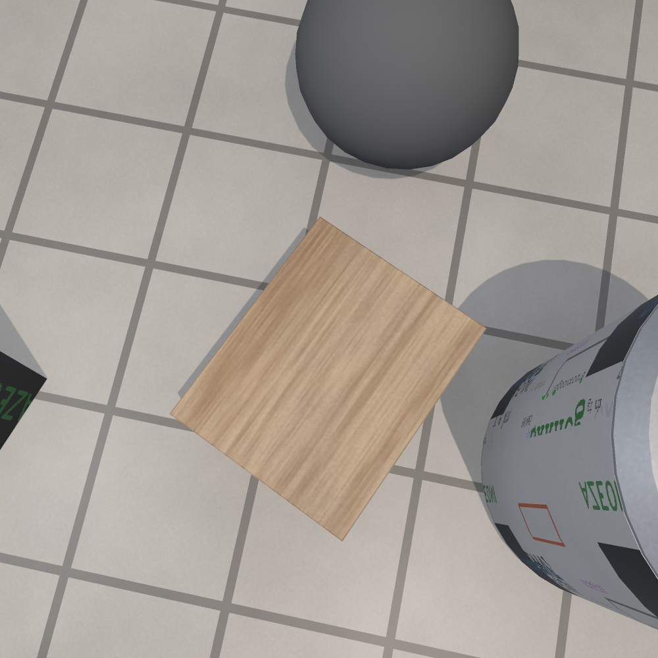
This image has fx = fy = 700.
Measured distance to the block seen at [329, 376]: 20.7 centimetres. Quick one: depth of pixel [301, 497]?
19.9 centimetres
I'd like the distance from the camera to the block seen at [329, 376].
20.7 centimetres
